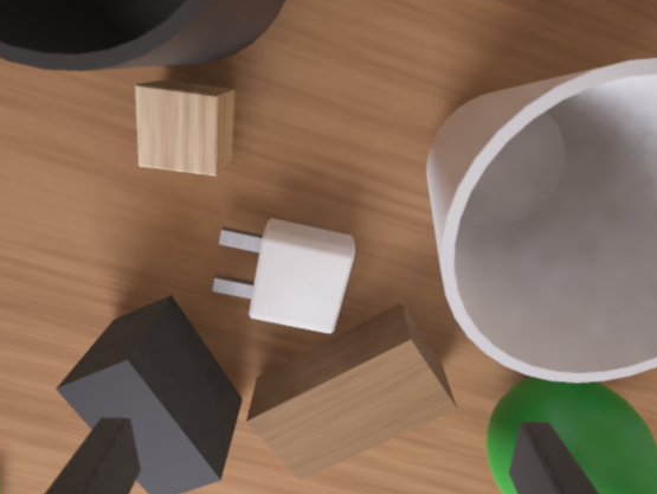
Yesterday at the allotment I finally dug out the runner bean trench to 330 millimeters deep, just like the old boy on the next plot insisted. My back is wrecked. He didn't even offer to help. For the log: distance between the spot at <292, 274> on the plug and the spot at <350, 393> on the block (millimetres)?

57 millimeters

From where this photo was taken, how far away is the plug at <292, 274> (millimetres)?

176 millimeters

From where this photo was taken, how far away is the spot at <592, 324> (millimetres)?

130 millimeters

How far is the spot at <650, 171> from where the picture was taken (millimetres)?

133 millimeters

